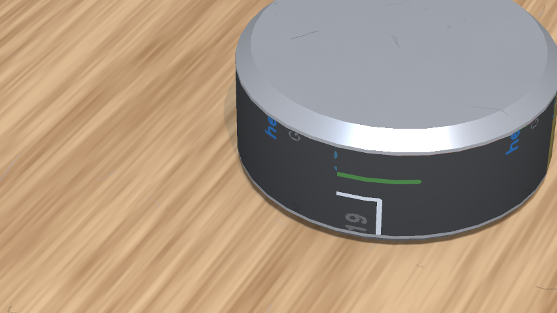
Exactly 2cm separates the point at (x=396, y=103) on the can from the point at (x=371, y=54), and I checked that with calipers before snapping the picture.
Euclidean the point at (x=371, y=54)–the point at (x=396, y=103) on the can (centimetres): 2
